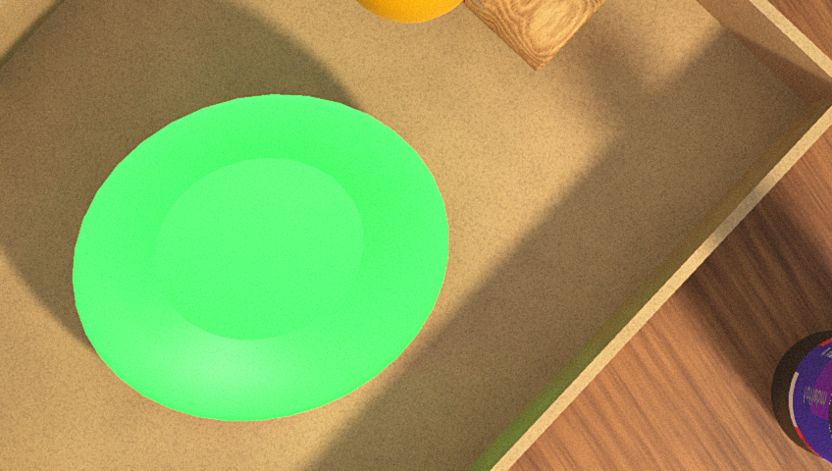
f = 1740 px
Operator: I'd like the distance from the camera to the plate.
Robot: 30.8 inches
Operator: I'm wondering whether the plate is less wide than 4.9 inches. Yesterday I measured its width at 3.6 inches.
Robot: Yes
